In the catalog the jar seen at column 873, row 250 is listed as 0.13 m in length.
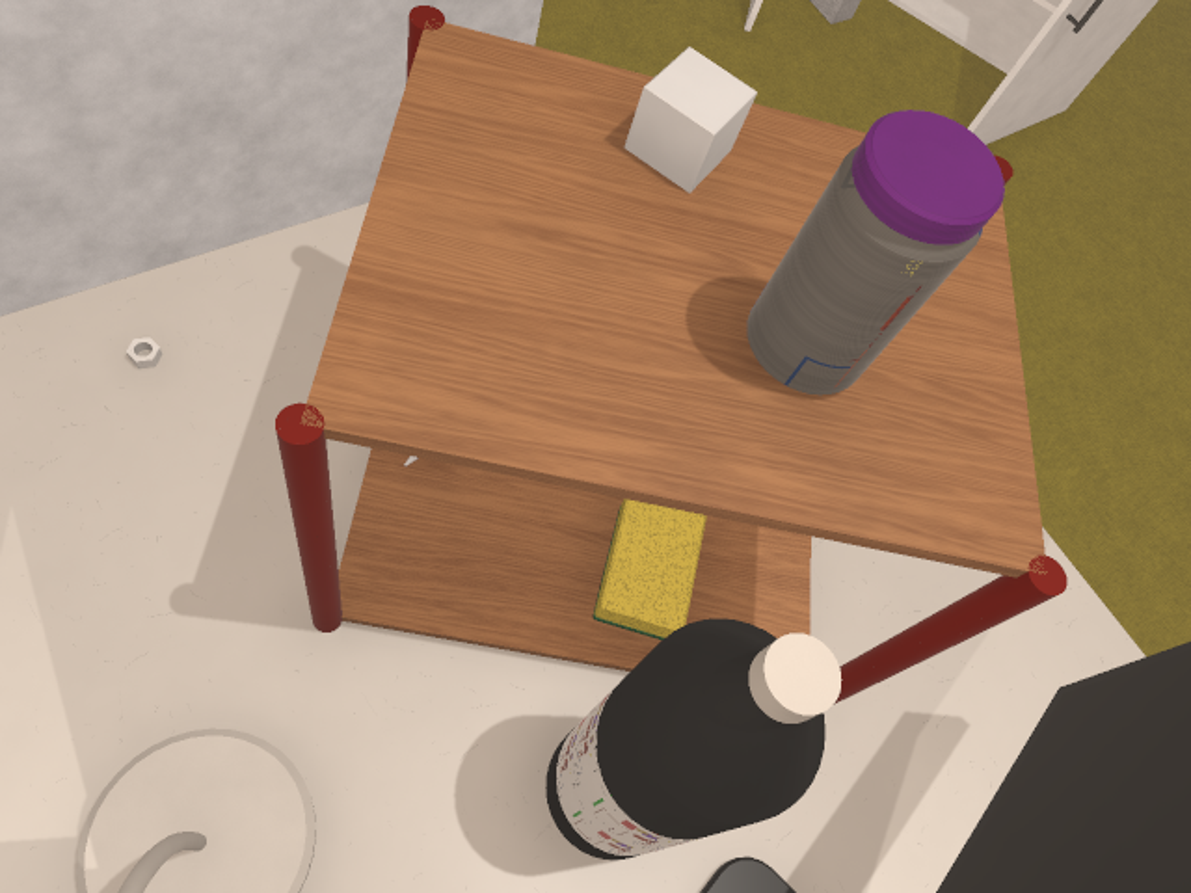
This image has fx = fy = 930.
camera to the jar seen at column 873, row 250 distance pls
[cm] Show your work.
Real size ≈ 13.0 cm (your figure)
Edge pixels: (768, 371), (969, 130)
Size in the image = √((969 − 768)² + (371 − 130)²) = 314 px
Depth = focal length × real size ÷ size in the image = 930 × 13.0 ÷ 314 = 38.5 cm
